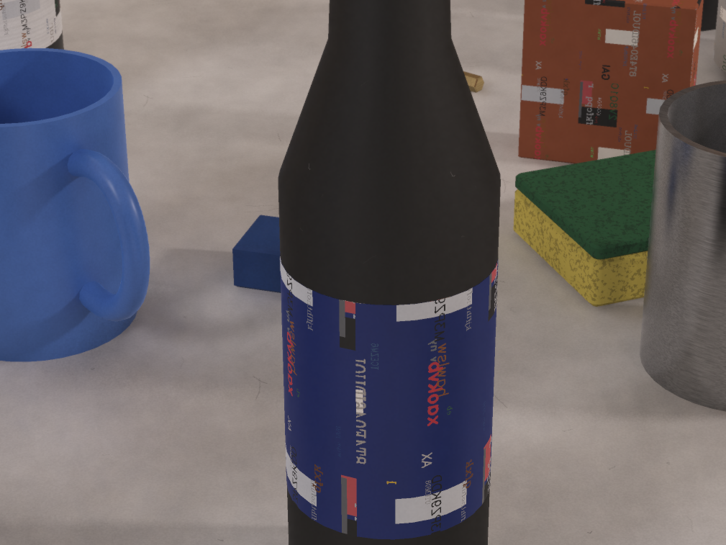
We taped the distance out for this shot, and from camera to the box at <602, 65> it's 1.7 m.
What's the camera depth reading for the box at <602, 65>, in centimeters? 170 centimeters
